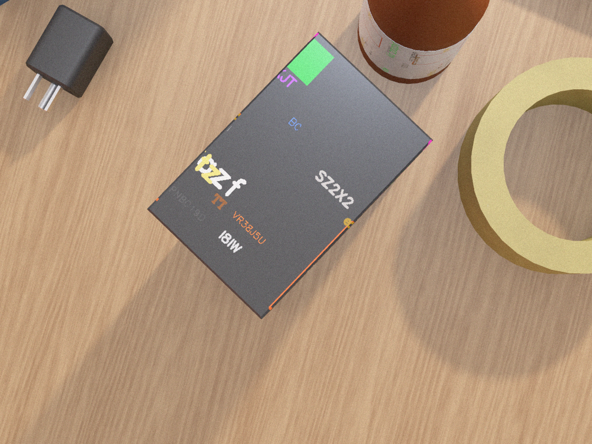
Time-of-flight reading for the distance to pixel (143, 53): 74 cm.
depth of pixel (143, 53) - 74 cm
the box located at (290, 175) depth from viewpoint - 54 cm
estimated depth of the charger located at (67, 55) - 70 cm
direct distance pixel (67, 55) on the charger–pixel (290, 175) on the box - 23 cm
